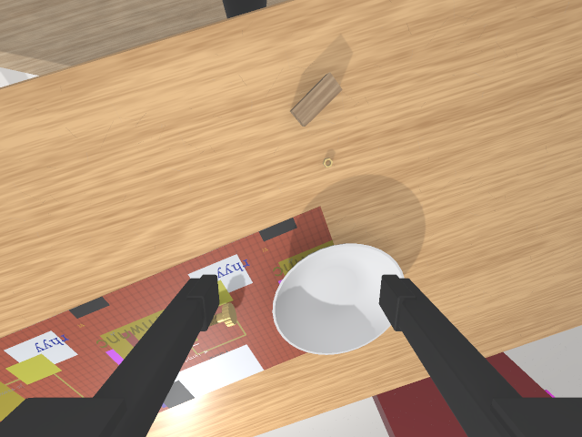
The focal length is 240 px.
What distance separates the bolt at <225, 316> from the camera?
Around 12 inches.

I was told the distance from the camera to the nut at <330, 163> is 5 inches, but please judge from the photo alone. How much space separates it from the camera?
Around 11 inches.

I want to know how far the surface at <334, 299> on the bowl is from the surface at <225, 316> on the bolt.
Around 6 inches.

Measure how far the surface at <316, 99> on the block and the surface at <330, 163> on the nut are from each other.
Around 3 inches.

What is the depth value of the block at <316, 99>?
Around 9 inches.

